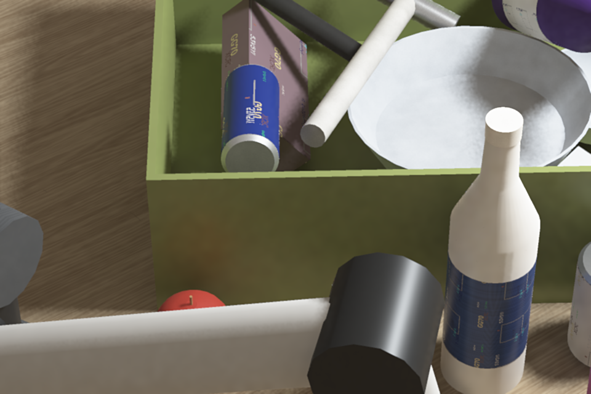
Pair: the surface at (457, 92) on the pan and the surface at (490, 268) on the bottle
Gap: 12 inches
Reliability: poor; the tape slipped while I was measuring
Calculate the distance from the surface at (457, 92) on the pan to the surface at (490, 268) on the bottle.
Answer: 14.2 inches.
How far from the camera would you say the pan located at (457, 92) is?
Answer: 75.1 inches.
